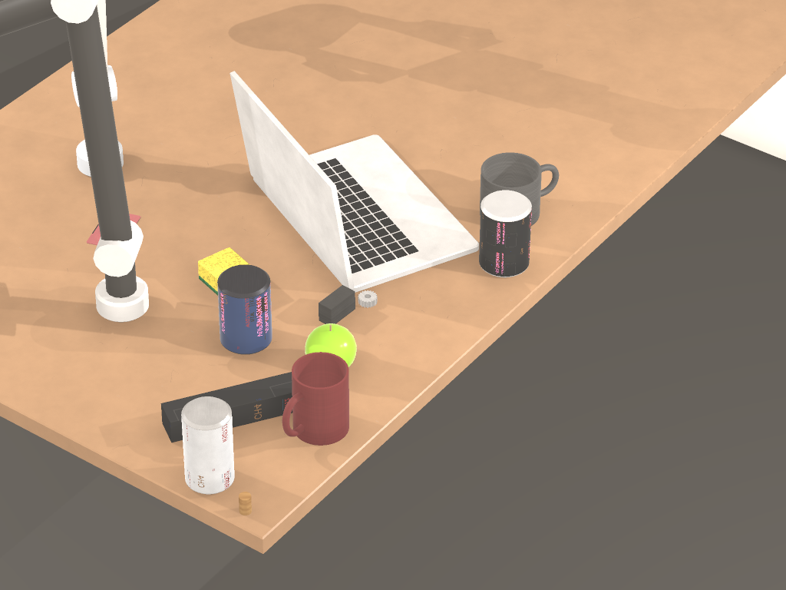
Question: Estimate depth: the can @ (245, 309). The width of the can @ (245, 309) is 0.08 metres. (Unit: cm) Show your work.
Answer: True size: about 8.0 cm (as stated)
Endpoints: (219, 310), (271, 308)
Size in pixels = sqrt((271 - 219)^2 + (310 - 308)^2) = 52 px
Focal length: about 2770 px
Depth = focal length * true size / size in pixels = 2770 * 8.0 / 52 = 426.2 cm
